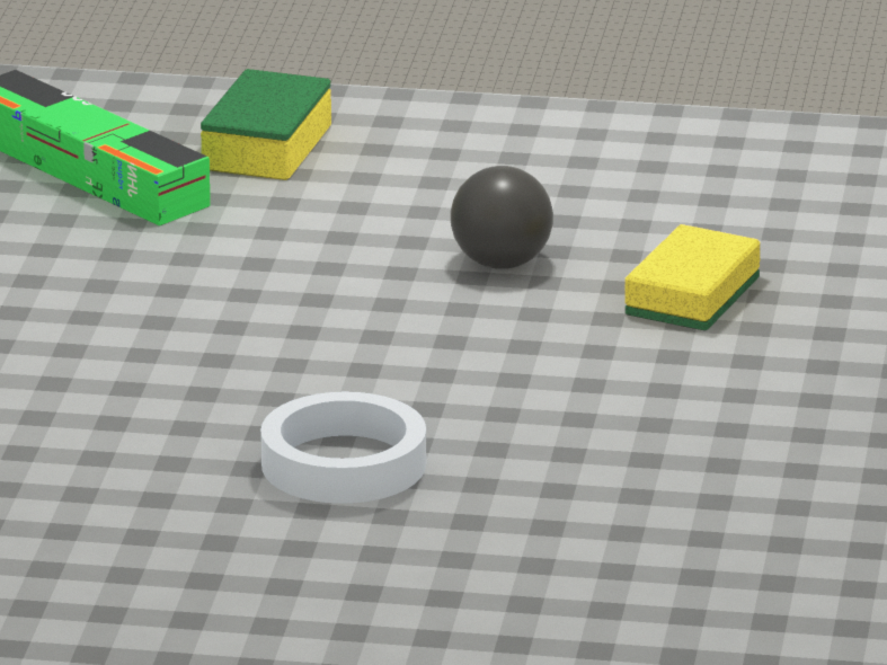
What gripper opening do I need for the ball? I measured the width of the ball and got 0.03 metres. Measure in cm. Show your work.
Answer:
Real size = 3.0 cm (given)
Answer: 3.0 cm
